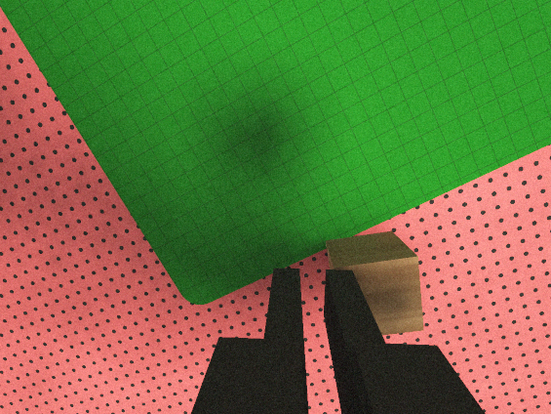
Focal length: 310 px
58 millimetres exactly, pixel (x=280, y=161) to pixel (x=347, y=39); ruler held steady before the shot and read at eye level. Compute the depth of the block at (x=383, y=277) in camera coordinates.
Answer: 117 millimetres.
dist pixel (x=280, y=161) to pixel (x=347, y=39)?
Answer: 58 millimetres.
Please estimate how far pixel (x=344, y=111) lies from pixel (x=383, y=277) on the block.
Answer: 72 millimetres.
